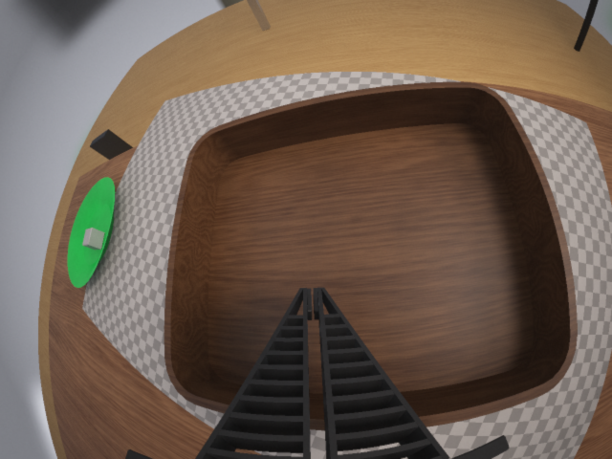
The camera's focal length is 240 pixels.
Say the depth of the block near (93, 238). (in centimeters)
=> 22.9cm
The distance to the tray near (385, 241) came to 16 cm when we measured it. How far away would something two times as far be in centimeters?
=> 32cm
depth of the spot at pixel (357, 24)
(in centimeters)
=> 164.5cm
